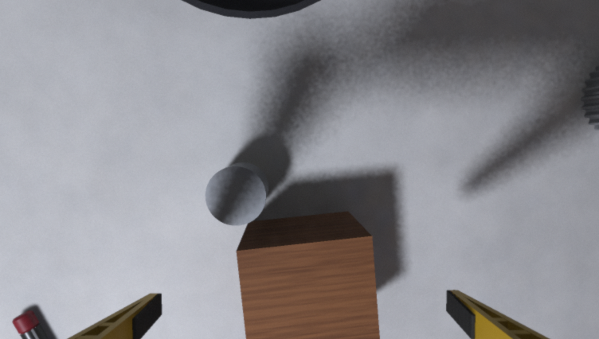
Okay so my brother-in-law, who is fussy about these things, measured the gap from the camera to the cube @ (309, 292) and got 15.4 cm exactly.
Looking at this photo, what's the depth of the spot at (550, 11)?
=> 20.6 cm
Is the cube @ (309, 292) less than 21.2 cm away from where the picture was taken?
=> yes
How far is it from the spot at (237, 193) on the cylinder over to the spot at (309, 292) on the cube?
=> 5.4 cm
